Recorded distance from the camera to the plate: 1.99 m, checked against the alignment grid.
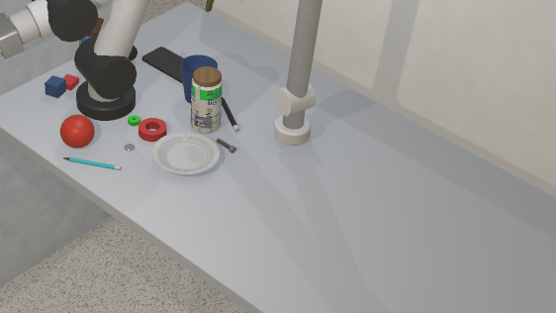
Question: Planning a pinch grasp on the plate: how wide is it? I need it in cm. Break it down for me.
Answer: Distance = 199.0 cm (from the question)
Edge pixels: (151, 153), (219, 153)
Apparent span = 219 - 151 = 68 px
Focal length ≈ 1120 px
Actual span = distance * apparent span / focal length = 199.0 * 68 / 1120 = 12.1 cm
